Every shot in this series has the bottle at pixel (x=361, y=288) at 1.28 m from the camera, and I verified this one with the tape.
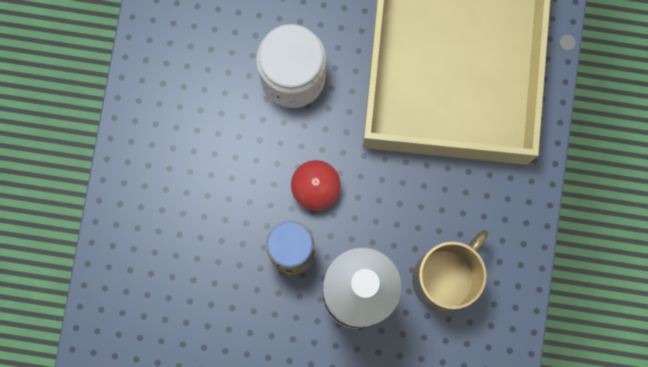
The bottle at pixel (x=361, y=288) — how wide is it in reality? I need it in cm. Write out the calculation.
Distance from the camera ≈ 128.0 cm (as stated)
Endpoints: (323, 288), (400, 288)
Size in pixels = 400 - 323 = 77 px
Focal length ≈ 1140 px
Actual size = distance from the camera × size in pixels / focal length = 128.0 × 77 / 1140 = 8.6 cm
